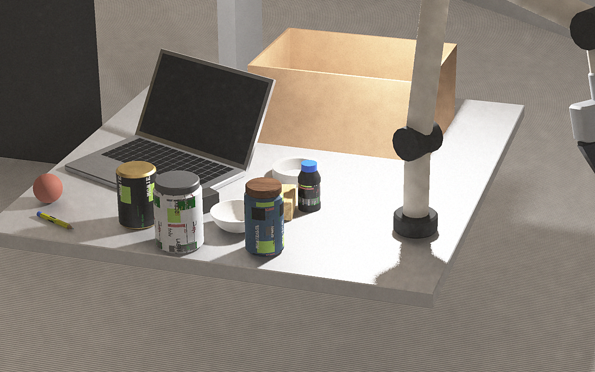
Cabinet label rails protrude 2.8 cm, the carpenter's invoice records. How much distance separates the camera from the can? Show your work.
Real size ≈ 6.5 cm
Edges: (117, 195), (152, 195)
Size in the image = 152 − 117 = 35 px
Focal length ≈ 1480 px
Depth = focal length × real size ÷ size in the image = 1480 × 6.5 ÷ 35 = 274.9 cm
